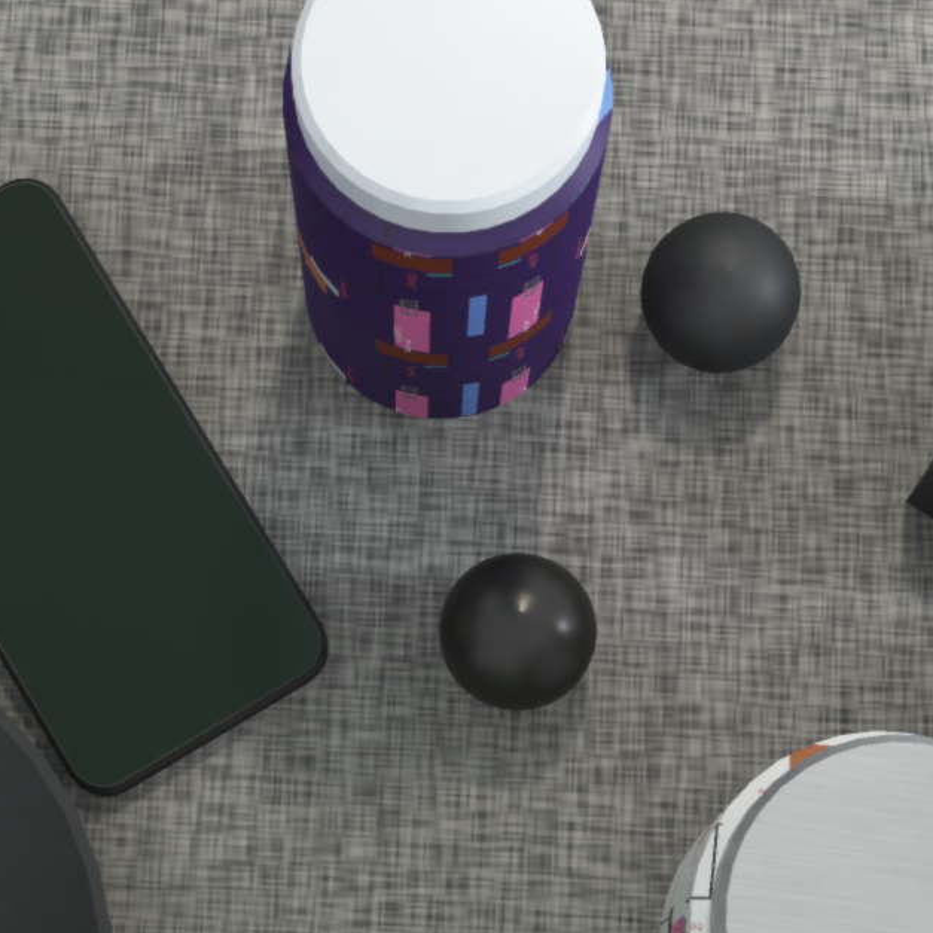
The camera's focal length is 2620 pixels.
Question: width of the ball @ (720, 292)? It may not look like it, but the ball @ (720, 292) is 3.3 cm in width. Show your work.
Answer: True span: about 3.3 cm (your figure)
So the width is 3.3 cm.
